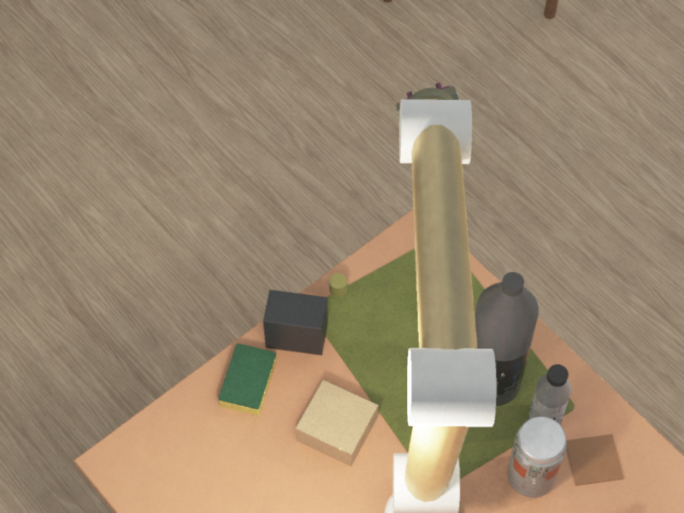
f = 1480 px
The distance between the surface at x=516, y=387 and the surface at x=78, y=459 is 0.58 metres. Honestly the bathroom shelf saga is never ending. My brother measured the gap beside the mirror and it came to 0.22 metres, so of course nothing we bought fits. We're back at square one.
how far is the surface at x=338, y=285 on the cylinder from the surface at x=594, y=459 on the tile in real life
Straight line: 0.42 metres.
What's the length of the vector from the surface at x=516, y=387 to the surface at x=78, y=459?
Straight line: 0.58 metres.
